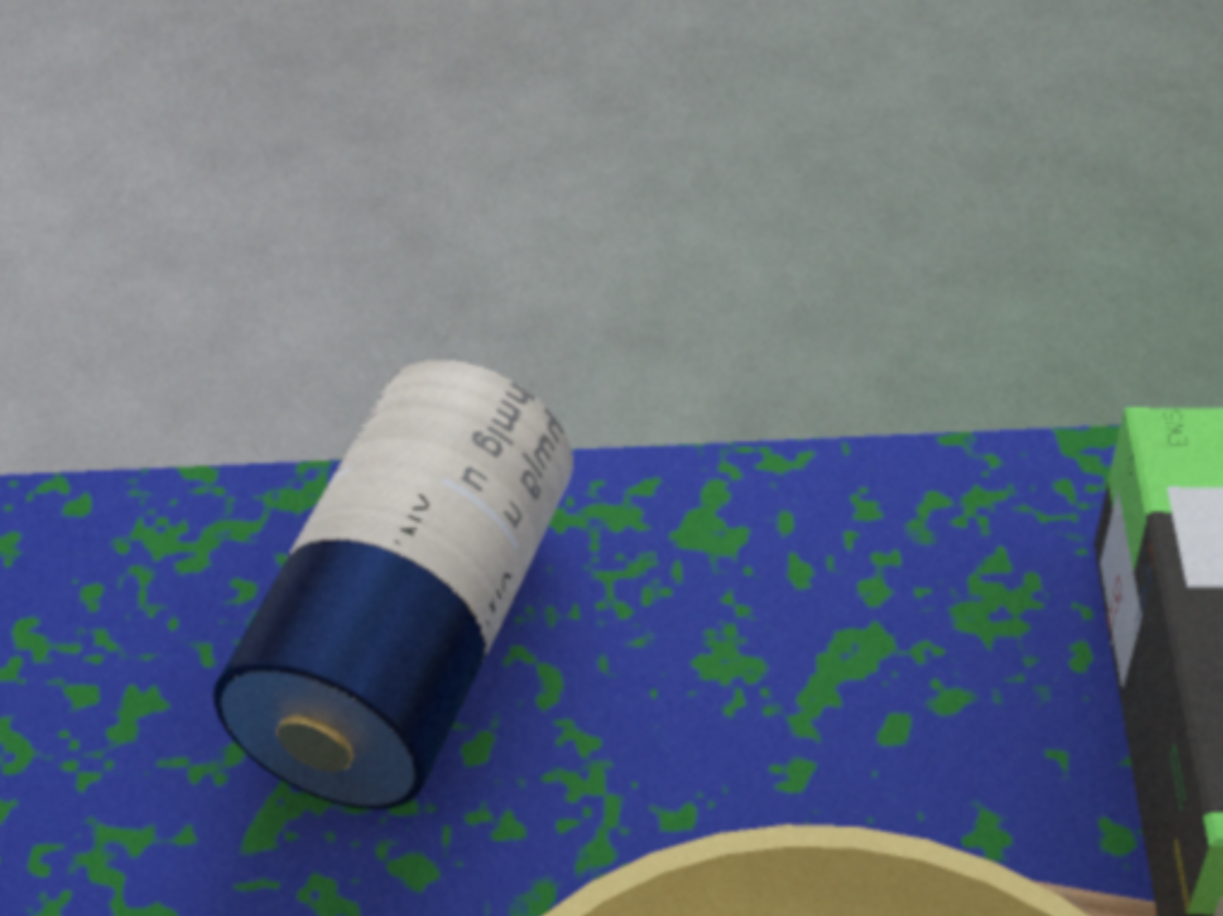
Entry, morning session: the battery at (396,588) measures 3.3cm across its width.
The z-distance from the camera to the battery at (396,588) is 32.9cm.
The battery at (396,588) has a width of 3.3cm.
